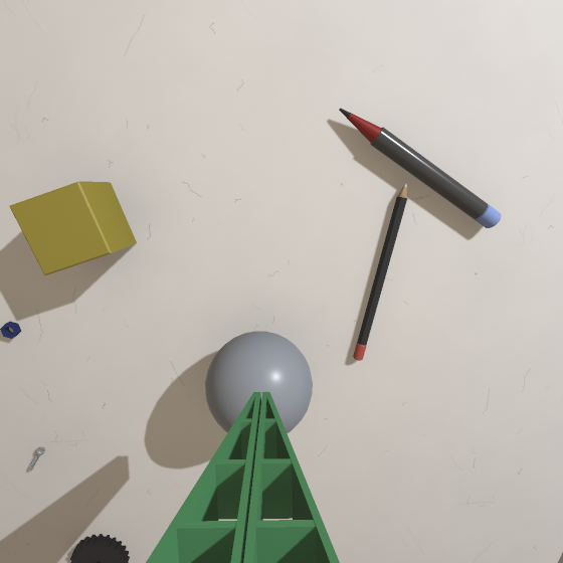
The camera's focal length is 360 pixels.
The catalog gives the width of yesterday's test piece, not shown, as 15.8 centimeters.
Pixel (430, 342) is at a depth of 26.1 centimeters.
